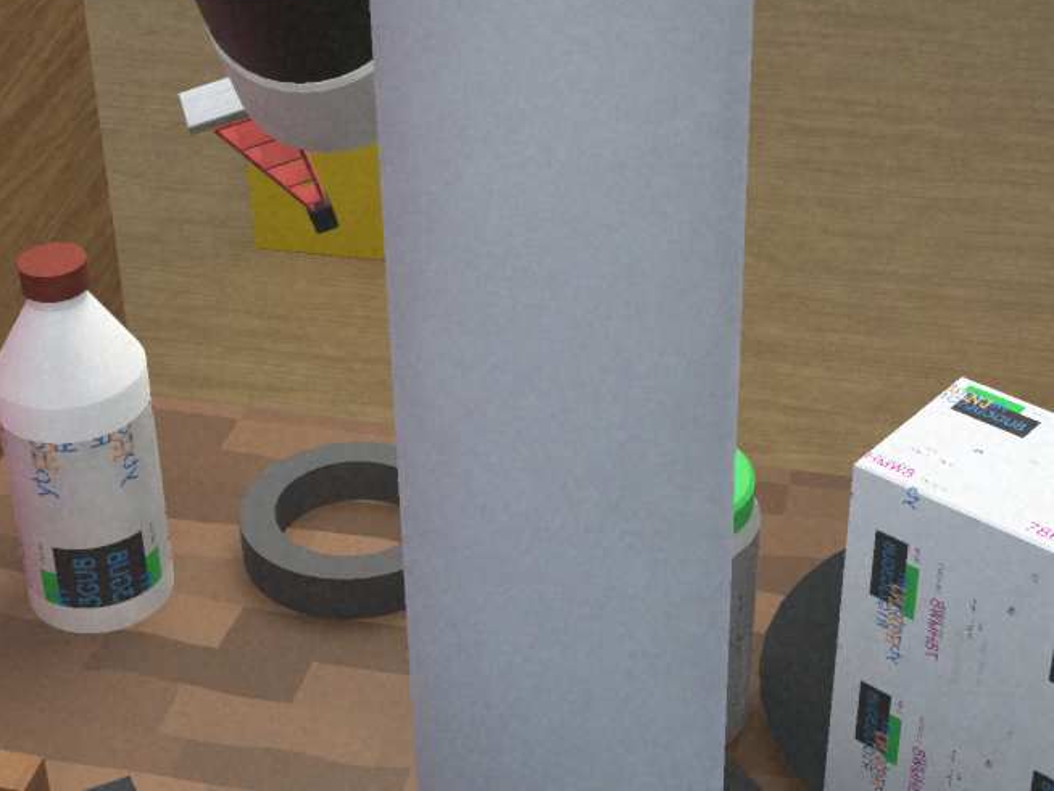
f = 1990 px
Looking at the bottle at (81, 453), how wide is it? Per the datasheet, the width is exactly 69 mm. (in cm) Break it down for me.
Real size: about 6.9 cm (your figure)
There's nothing to calculate: the width is 6.9 cm.
